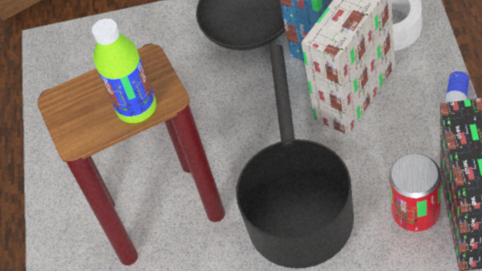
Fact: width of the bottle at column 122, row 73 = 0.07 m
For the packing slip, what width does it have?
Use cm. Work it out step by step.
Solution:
Physical size: about 7.0 cm (given)
No estimate is needed, so the answer is 7.0 cm.
